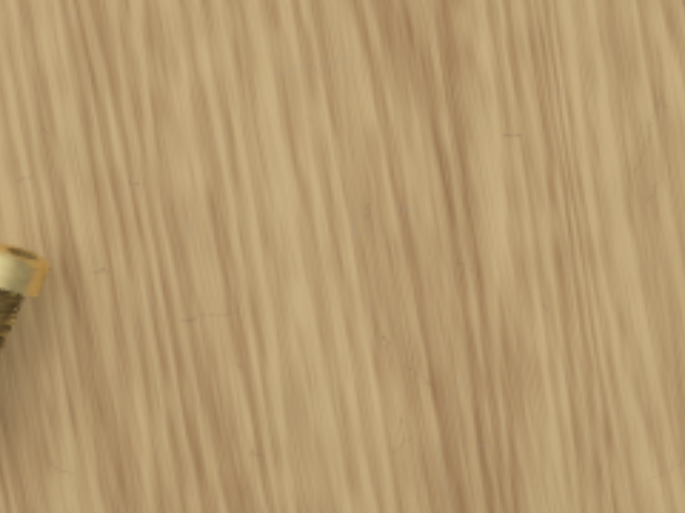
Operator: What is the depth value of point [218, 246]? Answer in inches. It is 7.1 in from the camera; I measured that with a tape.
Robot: 7.1
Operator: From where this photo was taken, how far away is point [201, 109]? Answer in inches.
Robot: 7.1
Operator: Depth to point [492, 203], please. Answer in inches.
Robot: 6.9
